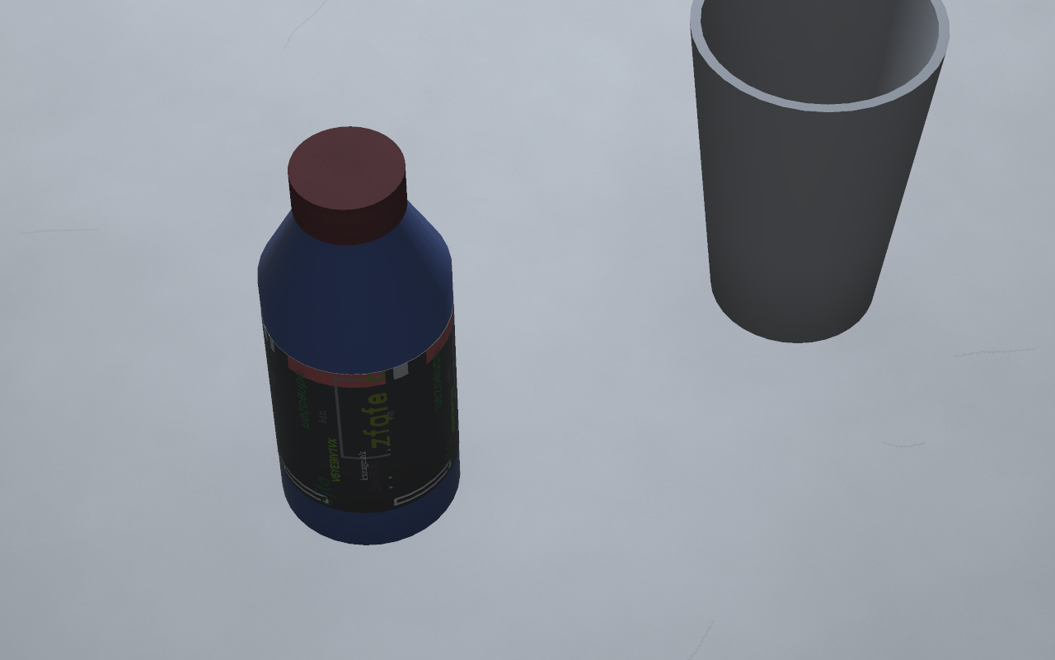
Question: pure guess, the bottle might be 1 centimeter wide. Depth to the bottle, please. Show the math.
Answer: True size ≈ 5.1 cm
Opposite edges: (264, 340), (454, 330)
Size in pixels = √((454 − 264)² + (340 − 330)²) = 190 px
Focal length ≈ 2600 px
Distance from the camera = focal length × true size ÷ size in pixels = 2600 × 5.1 ÷ 190 = 69.8 cm
